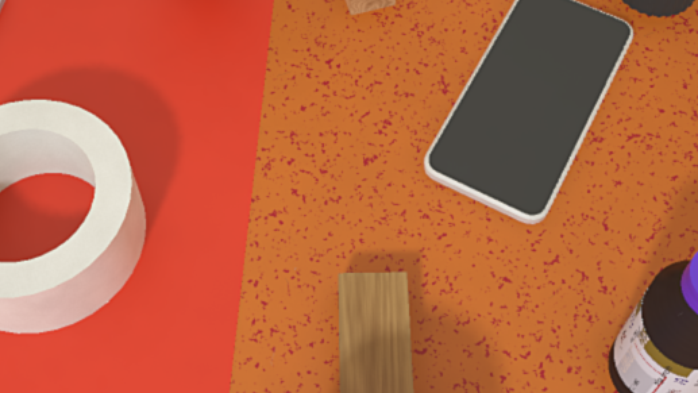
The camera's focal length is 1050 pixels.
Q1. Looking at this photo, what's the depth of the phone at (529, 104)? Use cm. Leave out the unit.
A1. 61

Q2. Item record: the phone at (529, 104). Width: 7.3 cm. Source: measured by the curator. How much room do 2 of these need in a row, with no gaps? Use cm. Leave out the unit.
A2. 14.6

